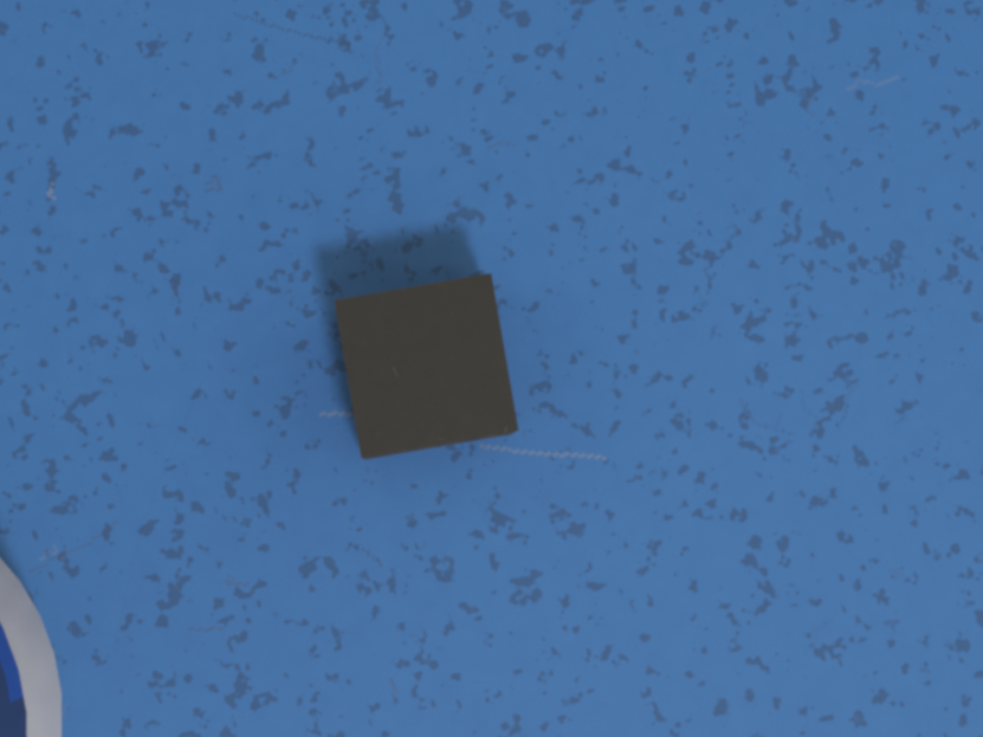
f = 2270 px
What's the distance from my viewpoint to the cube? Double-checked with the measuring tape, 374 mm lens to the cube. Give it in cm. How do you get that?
Distance from the camera ≈ 37.4 cm (your figure)
So the depth is 37.4 cm.
